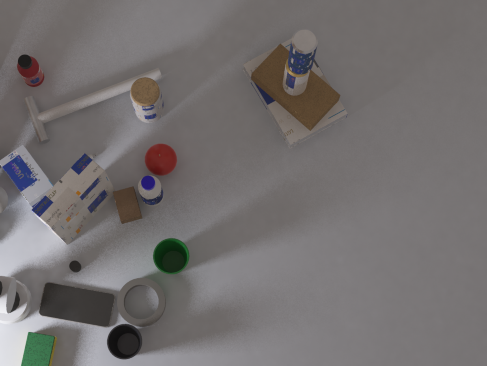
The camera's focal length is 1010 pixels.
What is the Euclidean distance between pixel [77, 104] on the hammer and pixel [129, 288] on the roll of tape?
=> 0.44 m
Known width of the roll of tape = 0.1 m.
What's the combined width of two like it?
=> 0.2 m
